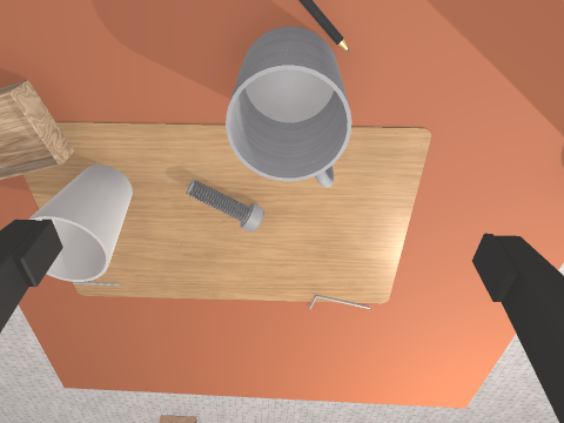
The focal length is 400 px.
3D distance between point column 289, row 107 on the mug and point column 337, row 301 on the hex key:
29 cm
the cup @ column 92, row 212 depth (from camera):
37 cm
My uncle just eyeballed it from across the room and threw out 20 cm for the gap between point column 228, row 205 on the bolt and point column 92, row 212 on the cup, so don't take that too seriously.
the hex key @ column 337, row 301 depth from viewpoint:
55 cm
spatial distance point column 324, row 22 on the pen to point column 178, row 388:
65 cm
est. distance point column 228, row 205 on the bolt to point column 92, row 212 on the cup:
14 cm
